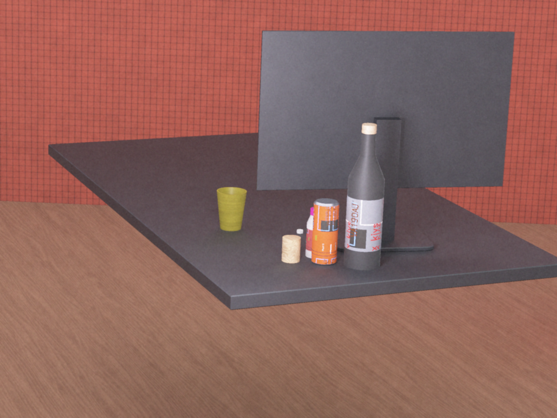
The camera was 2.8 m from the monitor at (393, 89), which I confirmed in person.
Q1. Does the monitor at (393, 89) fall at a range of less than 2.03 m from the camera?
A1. no

